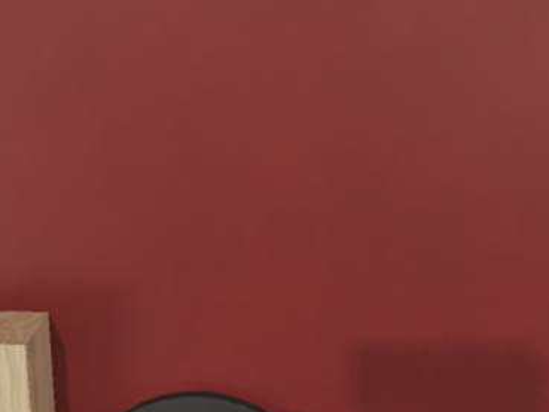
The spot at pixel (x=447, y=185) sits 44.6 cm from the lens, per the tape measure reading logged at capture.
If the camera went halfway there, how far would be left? 22.3 cm
